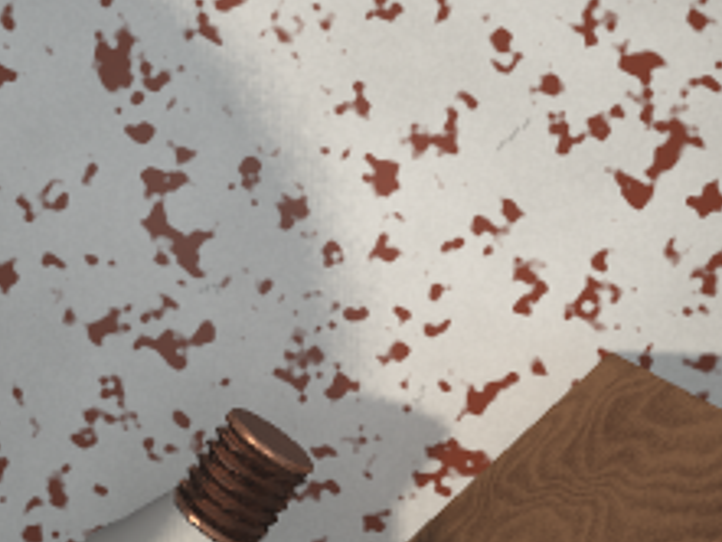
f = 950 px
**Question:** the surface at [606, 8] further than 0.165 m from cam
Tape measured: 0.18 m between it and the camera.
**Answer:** Yep.

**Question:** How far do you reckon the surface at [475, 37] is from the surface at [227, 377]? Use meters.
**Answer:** 0.077 m.

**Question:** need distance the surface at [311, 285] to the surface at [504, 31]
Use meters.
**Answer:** 0.057 m.

